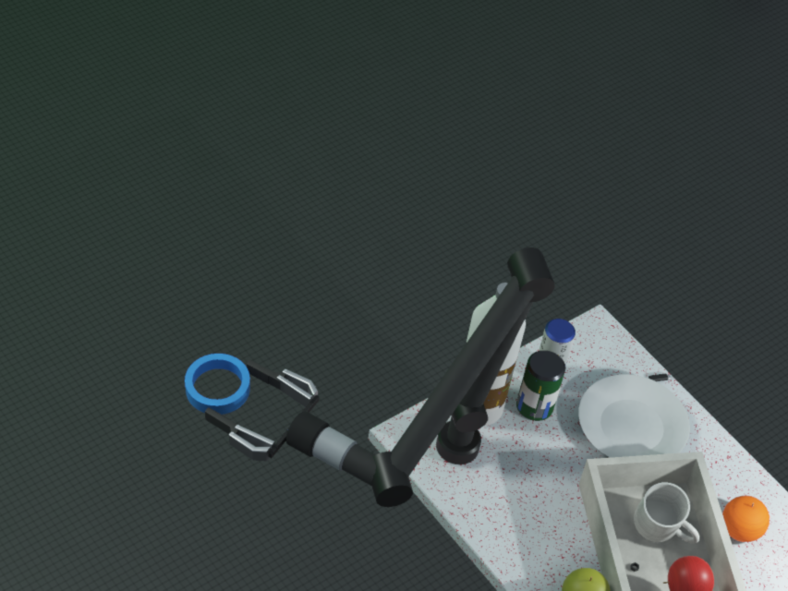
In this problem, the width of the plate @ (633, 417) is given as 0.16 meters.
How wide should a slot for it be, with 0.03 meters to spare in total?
0.19 meters
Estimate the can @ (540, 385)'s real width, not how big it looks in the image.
0.05 meters
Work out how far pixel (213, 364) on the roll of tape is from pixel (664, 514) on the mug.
0.67 meters
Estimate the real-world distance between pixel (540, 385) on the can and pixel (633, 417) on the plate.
0.17 meters
